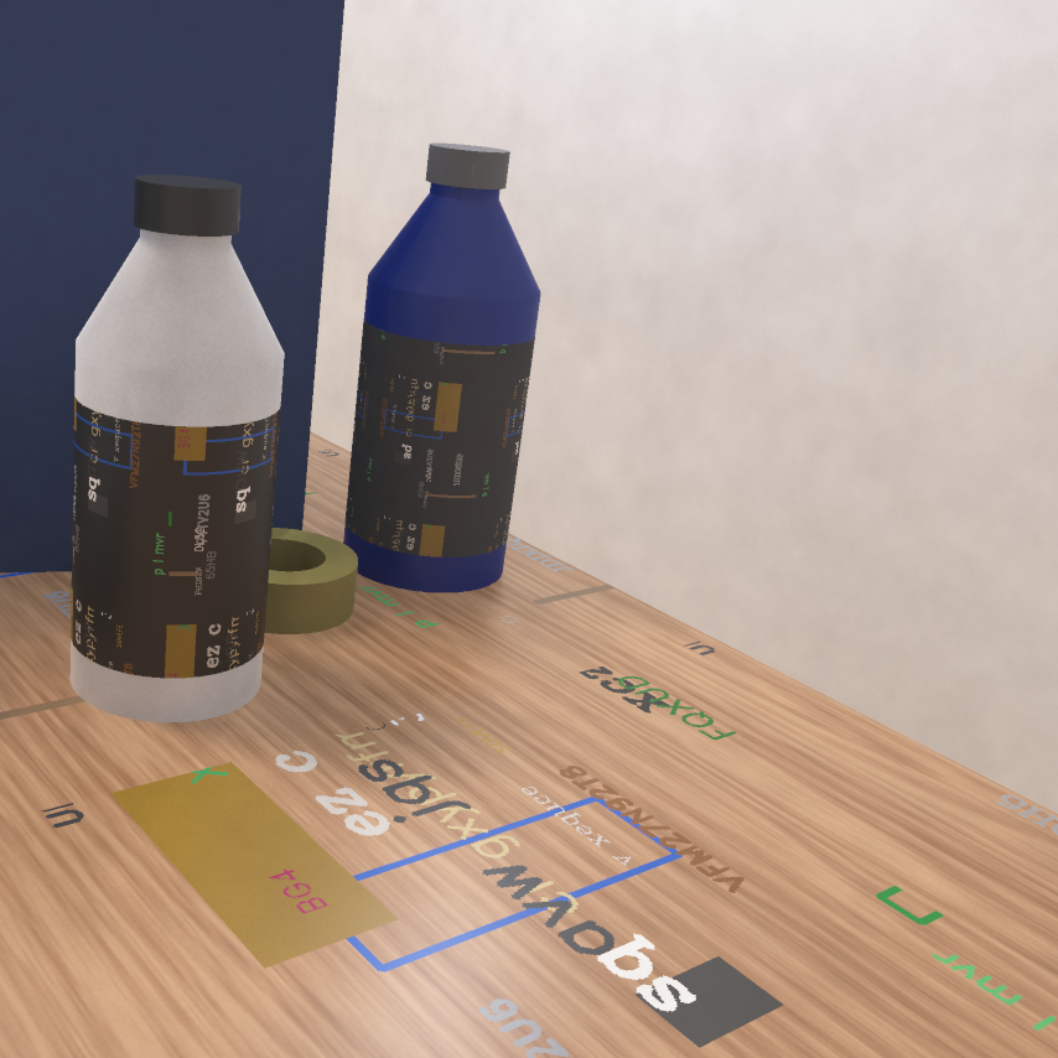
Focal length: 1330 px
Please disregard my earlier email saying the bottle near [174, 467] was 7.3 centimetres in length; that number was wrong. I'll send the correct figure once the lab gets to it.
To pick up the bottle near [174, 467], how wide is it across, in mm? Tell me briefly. 59 millimetres
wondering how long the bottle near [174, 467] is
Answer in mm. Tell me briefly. Roughly 160 millimetres.
